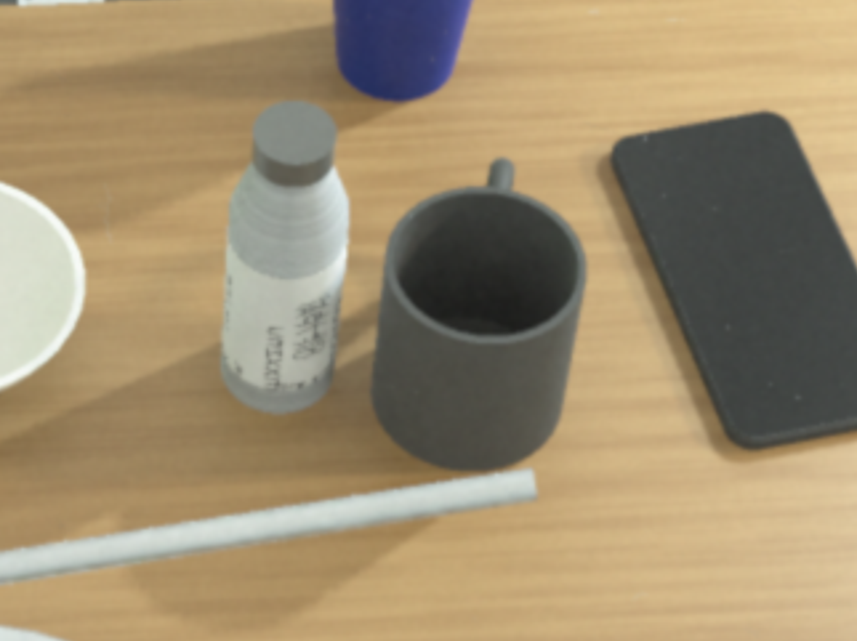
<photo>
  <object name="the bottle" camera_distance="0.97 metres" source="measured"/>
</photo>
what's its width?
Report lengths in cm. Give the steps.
Depth = 97.0 cm (from the question)
Endpoints: (226, 252), (345, 261)
Size in pixels = sqrt((345 - 226)**2 + (261 - 252)**2) = 119 px
Focal length ~ 3500 px
Physical size = depth * size in pixels / focal length = 97.0 * 119 / 3500 = 3.3 cm
